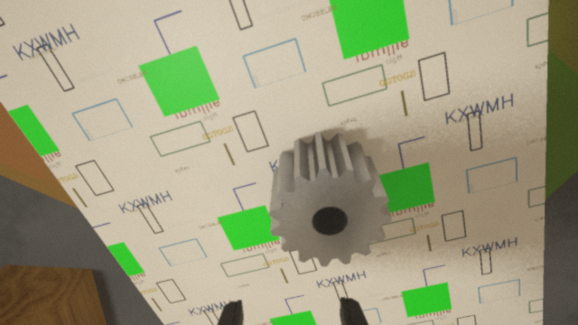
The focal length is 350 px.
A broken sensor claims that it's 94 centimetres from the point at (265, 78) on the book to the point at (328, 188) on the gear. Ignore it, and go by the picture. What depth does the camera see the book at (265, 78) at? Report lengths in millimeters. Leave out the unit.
100
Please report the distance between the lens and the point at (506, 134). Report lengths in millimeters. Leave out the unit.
107
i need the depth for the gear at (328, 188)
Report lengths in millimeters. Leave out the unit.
90
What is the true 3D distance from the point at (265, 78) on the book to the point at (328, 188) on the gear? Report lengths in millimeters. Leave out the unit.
36
